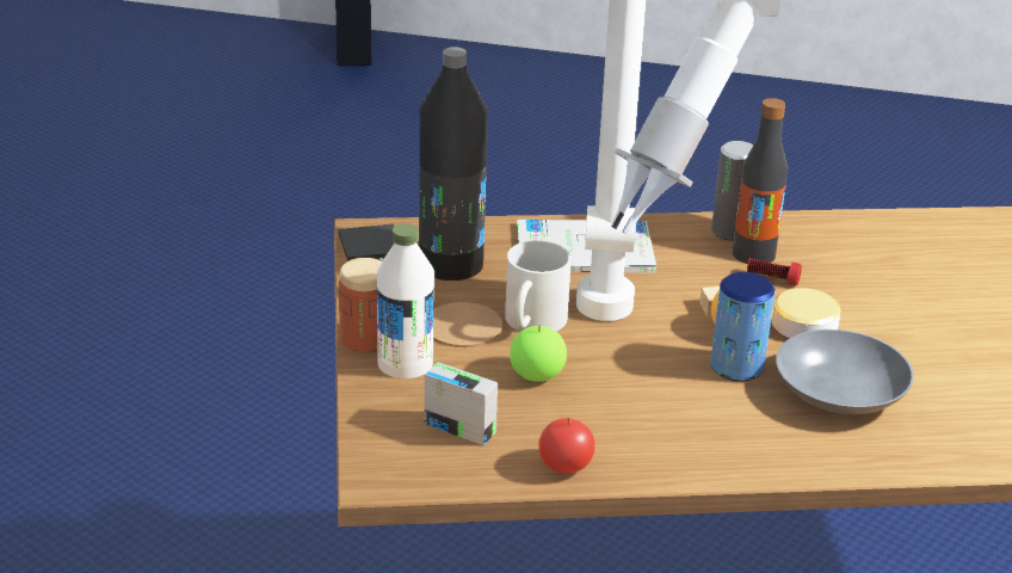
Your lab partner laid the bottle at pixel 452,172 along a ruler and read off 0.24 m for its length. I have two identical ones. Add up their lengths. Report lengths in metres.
0.48
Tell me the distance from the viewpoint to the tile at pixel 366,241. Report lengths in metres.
1.68
